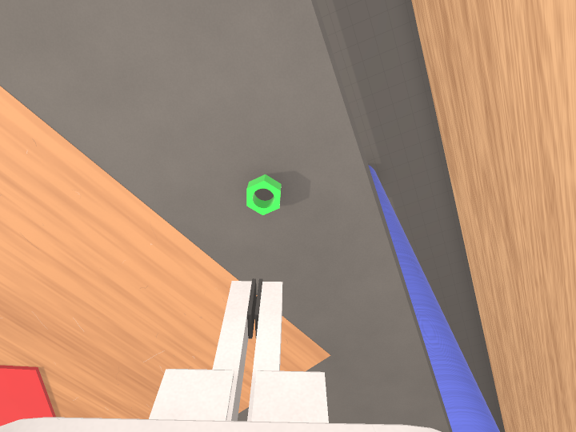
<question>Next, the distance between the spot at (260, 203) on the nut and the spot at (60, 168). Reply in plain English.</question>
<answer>The vector from the spot at (260, 203) on the nut to the spot at (60, 168) has a length of 10 centimeters.</answer>
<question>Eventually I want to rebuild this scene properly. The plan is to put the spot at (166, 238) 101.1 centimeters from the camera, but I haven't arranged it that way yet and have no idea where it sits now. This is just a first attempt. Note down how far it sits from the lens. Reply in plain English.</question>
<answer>Relative to the camera, the spot at (166, 238) sits at a depth of 20.9 centimeters.</answer>
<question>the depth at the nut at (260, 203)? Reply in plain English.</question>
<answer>The camera is separated from the nut at (260, 203) by 19.3 centimeters.</answer>
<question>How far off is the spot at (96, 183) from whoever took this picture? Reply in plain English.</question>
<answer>The distance from the camera to the spot at (96, 183) is 19.4 centimeters.</answer>
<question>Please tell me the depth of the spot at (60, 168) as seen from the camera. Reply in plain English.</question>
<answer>The depth of the spot at (60, 168) is 19.1 centimeters.</answer>
